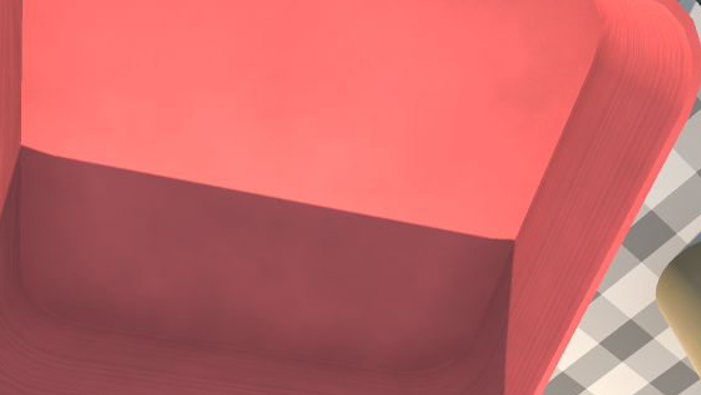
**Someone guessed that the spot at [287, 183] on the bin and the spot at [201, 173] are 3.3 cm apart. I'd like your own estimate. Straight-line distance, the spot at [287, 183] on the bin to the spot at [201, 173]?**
approx 4.3 cm

